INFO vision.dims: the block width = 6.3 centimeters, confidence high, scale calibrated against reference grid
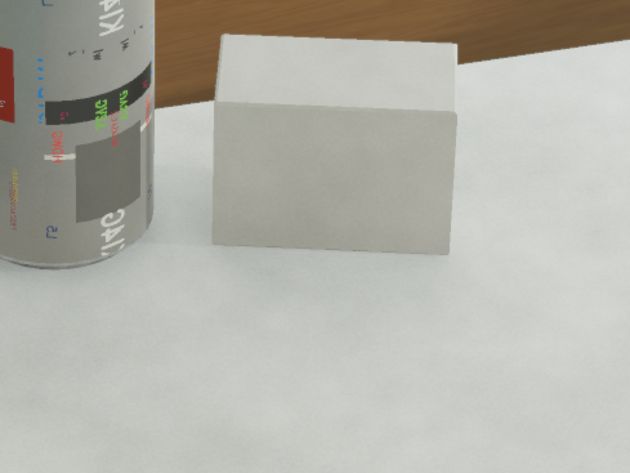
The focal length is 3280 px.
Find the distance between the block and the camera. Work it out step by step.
Physical span = 6.3 cm (from the question)
Endpoints: (214, 139), (454, 149)
Span in pixels = sqrt((454 - 214)^2 + (149 - 139)^2) = 240 px
Distance = focal length * physical span / span in pixels = 3280 * 6.3 / 240 = 86.1 cm
